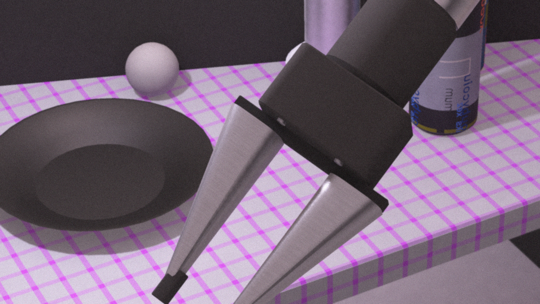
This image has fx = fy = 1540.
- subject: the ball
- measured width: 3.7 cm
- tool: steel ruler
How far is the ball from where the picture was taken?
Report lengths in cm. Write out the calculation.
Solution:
Physical size = 3.7 cm, as given
Opposite edges: (133, 50), (171, 88)
Size in pixels = sqrt((171 - 133)**2 + (88 - 50)**2) = 54 px
Depth = focal length * physical size / size in pixels = 1540 * 3.7 / 54 = 105.5 cm
